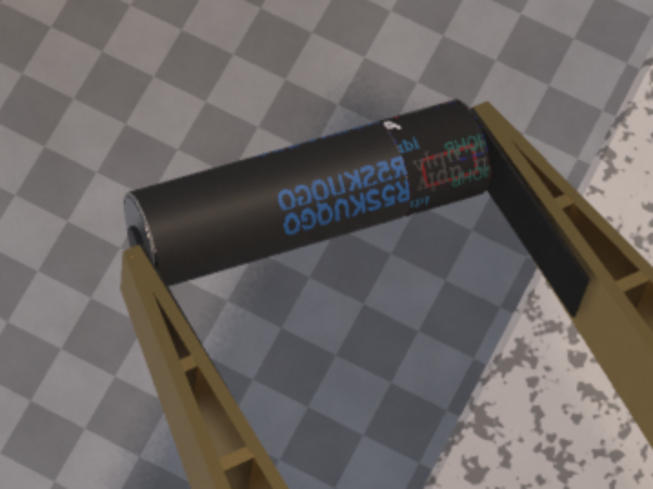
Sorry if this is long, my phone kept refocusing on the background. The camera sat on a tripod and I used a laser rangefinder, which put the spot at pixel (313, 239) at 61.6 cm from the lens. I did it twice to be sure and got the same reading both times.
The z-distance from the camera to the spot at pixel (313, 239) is 61.6 cm.
